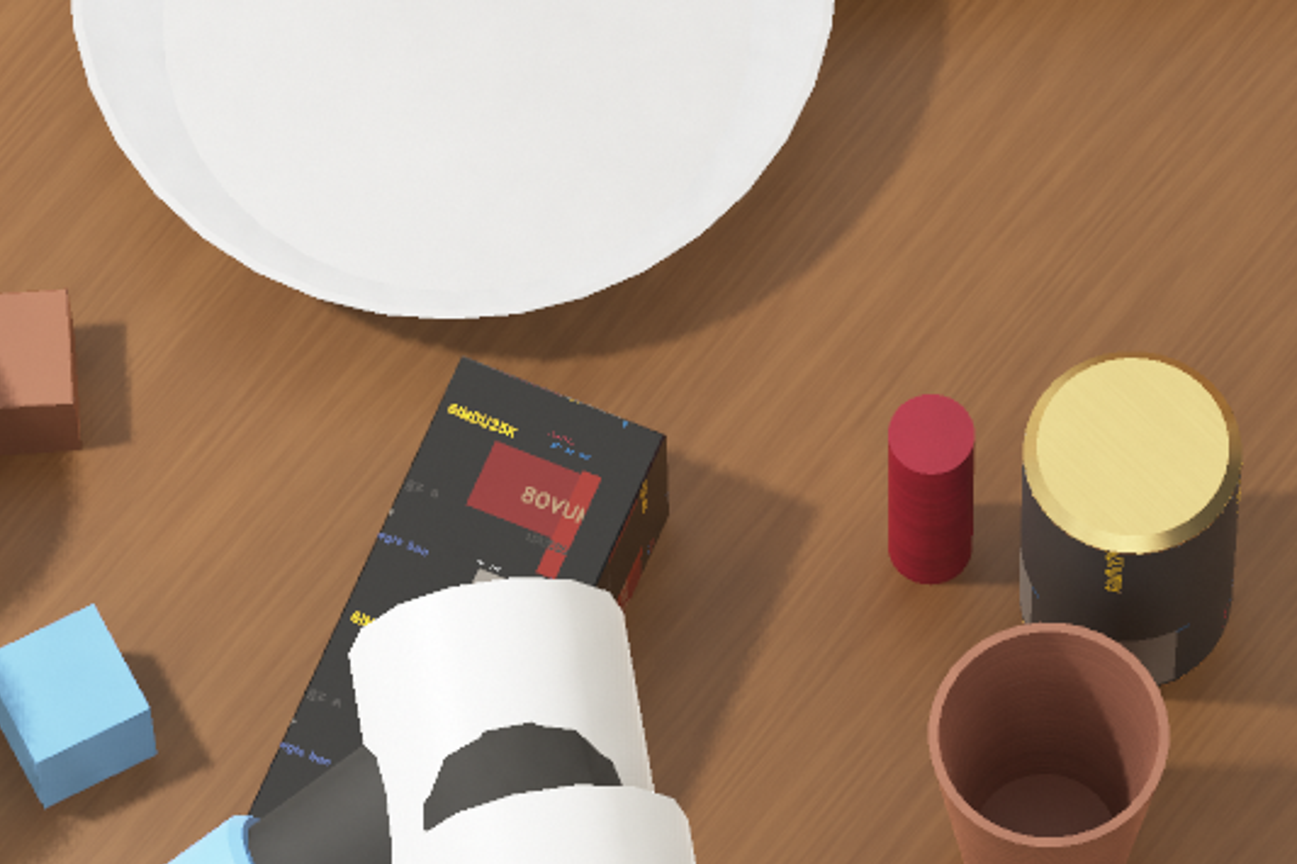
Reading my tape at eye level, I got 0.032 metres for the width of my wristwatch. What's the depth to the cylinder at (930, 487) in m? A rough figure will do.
3.7 metres

